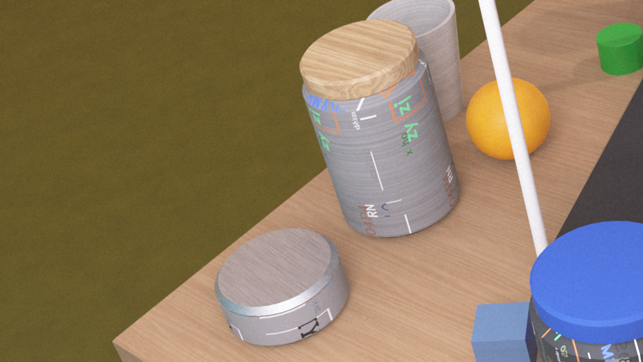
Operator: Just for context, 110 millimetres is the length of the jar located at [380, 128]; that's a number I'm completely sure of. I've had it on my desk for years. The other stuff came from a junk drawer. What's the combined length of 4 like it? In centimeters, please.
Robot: 44 cm.
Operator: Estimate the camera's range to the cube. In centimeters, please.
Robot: 51.7 cm.
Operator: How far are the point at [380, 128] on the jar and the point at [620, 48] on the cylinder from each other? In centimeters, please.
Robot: 17.5 cm.
